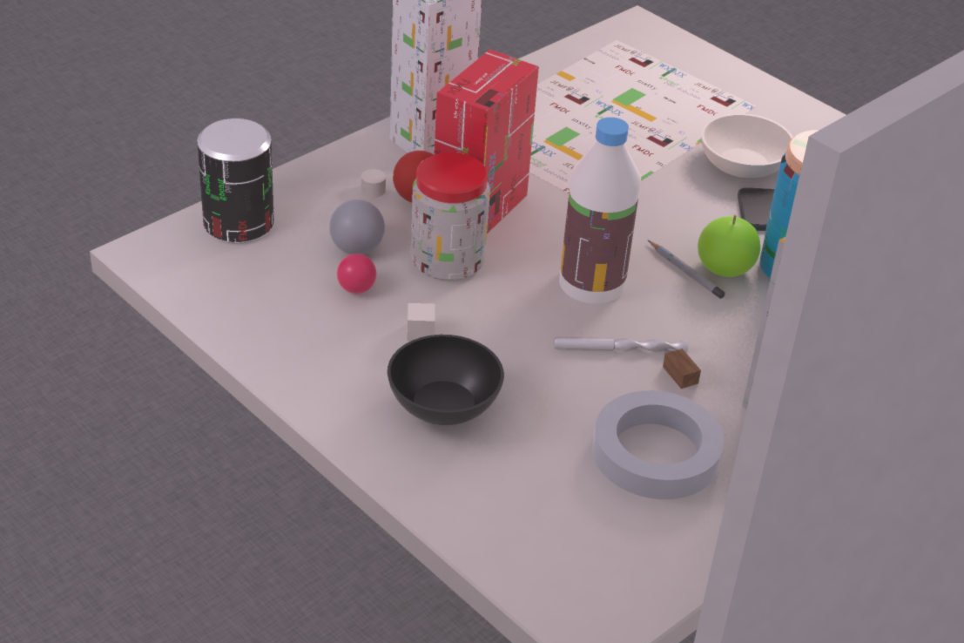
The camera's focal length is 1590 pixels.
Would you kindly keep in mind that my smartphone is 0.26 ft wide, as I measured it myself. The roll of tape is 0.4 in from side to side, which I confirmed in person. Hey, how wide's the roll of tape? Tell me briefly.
That 0.4 in doesn't fit this picture. I'd estimate 0.4 ft.
